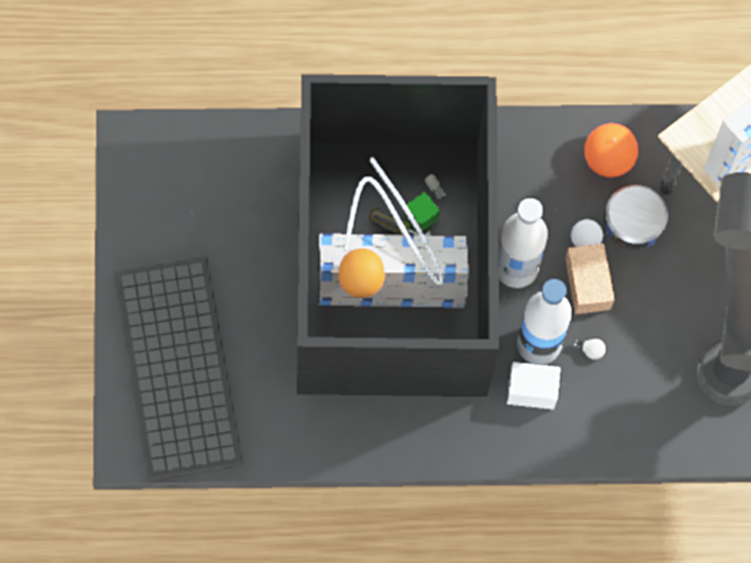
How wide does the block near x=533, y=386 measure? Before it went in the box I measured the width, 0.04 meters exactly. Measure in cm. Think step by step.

Real span ≈ 4.0 cm, as given
So the width is 4.0 cm.
